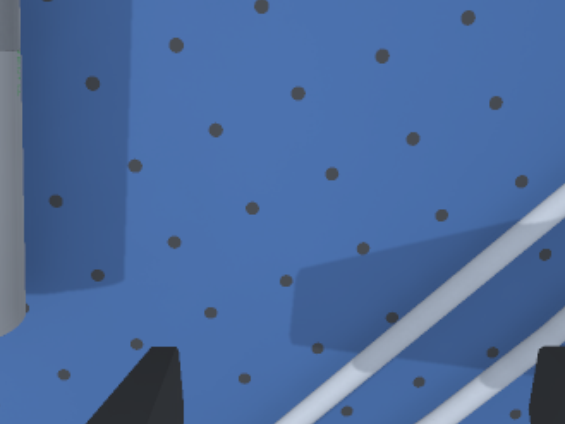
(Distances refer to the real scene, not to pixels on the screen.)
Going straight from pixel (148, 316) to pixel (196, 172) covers 3 cm.
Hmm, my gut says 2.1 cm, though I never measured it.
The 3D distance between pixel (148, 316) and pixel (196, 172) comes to 3 cm.
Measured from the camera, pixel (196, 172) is 11.2 cm away.
